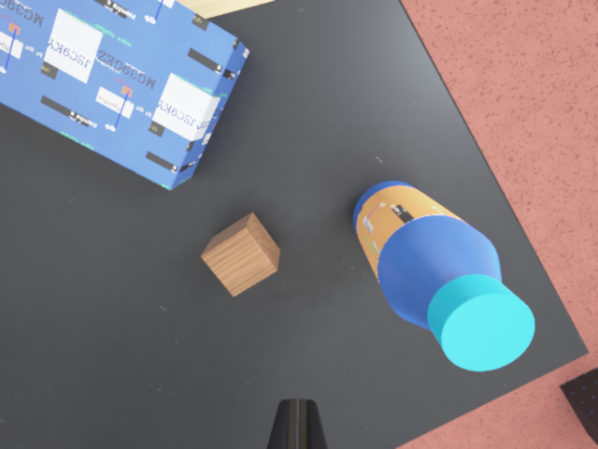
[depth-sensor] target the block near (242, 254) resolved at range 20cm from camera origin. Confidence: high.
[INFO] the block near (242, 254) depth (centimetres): 20
